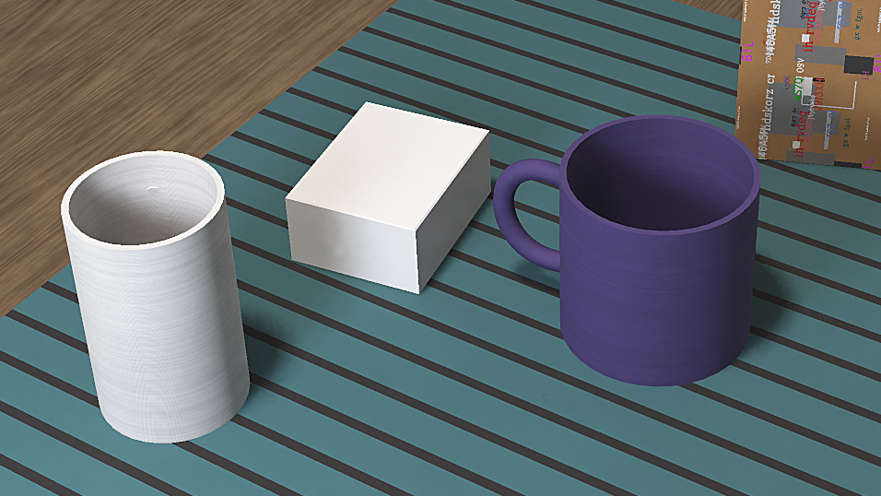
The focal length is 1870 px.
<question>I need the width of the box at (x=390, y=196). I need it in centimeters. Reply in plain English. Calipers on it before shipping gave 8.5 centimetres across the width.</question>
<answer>For the box at (x=390, y=196), the width is 8.5 centimetres.</answer>
